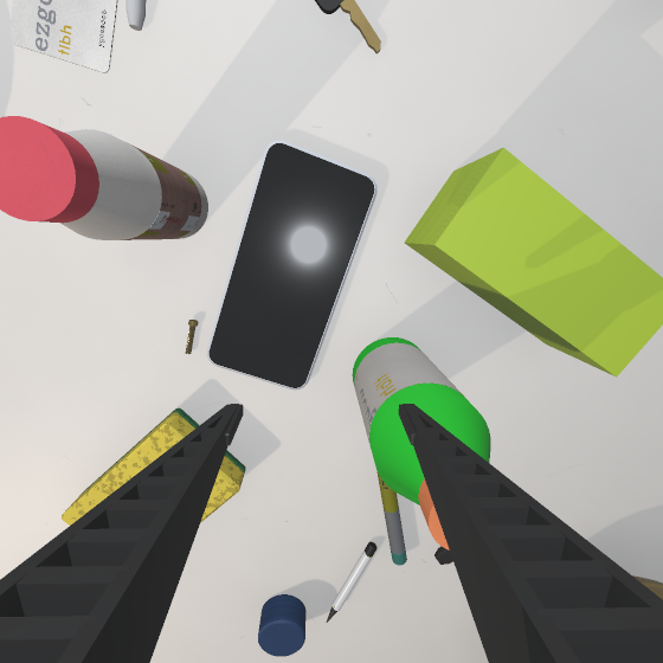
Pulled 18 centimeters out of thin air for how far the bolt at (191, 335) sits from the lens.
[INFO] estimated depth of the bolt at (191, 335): 25 centimeters
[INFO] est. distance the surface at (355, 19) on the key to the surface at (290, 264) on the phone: 14 centimeters
